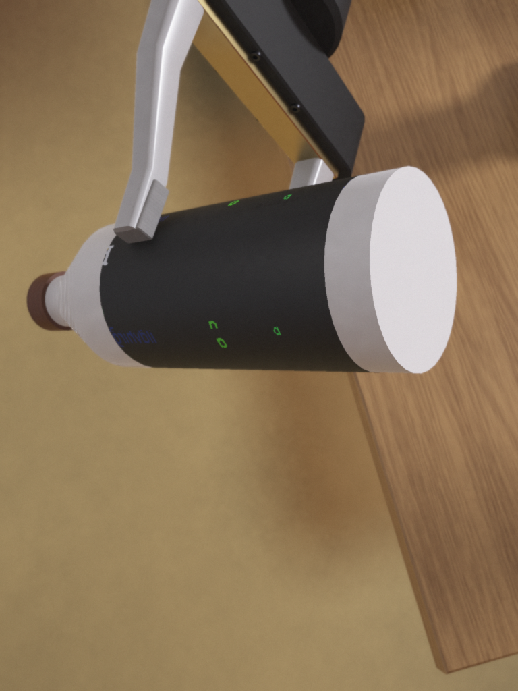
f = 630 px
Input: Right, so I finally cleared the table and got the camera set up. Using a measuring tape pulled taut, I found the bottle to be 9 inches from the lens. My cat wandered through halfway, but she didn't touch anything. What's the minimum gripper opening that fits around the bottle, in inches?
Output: approximately 3 inches
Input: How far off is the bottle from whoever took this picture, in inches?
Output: 9 inches
